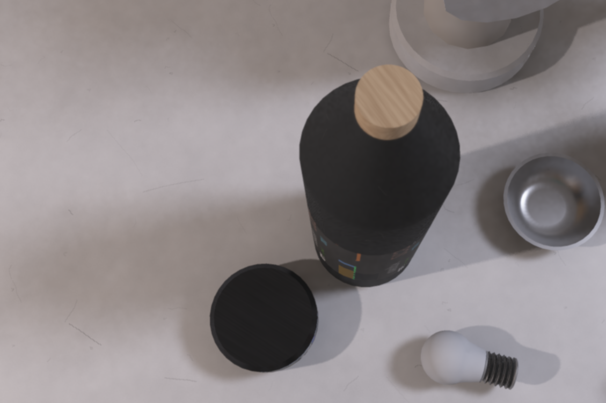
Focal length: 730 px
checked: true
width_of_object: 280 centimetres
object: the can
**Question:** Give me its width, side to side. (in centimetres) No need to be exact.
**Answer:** It looks closer to 8 centimetres, so I'd double-check that 280 centimetres.

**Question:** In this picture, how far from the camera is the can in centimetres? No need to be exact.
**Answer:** 57 centimetres.

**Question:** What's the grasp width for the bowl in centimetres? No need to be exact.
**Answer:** 8 centimetres.

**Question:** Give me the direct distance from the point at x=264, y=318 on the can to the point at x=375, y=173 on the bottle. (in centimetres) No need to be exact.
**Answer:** 25 centimetres.

